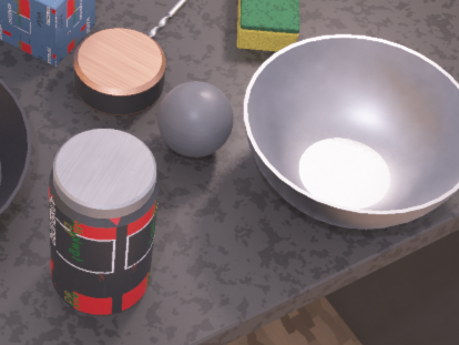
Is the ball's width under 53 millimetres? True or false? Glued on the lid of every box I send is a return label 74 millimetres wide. false
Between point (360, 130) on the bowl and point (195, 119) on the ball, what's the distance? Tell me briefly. roughly 169 millimetres
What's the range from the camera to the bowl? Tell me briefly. It's roughly 1007 millimetres from the lens.
